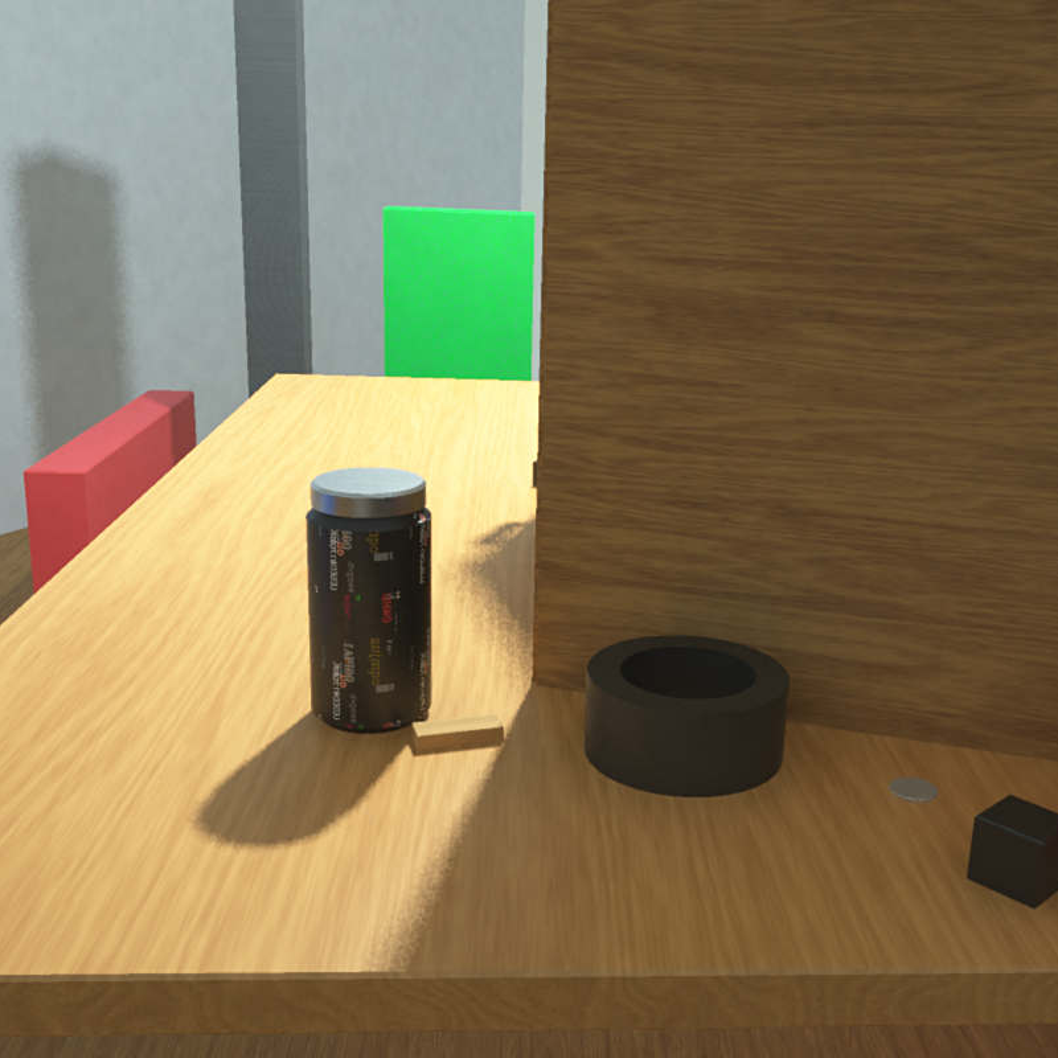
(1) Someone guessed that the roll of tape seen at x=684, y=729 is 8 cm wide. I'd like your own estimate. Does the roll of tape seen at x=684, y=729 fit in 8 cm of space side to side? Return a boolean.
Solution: false
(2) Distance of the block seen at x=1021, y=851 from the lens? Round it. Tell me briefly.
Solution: The camera is 60 cm from the block seen at x=1021, y=851.
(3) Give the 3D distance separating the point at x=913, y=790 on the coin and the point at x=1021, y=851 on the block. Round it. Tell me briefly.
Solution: Approximately 11 cm.
